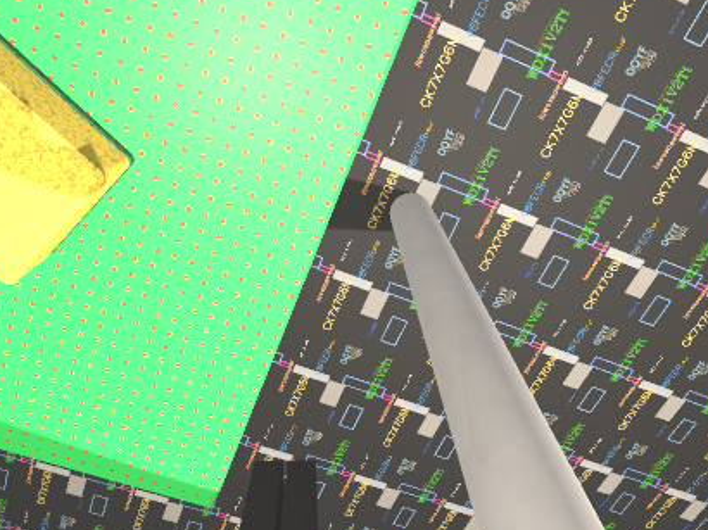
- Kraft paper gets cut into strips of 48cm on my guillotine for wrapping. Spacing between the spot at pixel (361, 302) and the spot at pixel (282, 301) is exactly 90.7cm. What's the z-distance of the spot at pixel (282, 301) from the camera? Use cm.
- 25.2cm
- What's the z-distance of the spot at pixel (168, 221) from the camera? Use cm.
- 23.5cm
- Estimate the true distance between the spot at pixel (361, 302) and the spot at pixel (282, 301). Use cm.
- 90.7cm
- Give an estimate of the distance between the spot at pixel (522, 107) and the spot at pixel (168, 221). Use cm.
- 90.6cm
